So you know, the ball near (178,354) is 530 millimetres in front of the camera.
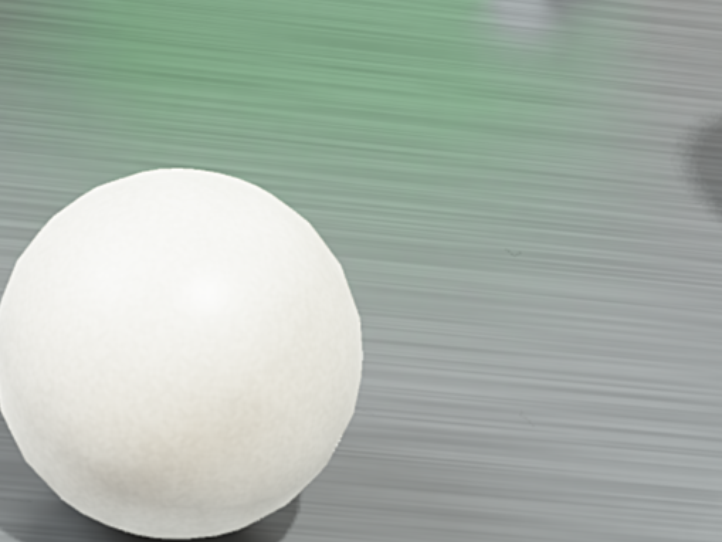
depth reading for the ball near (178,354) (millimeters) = 530
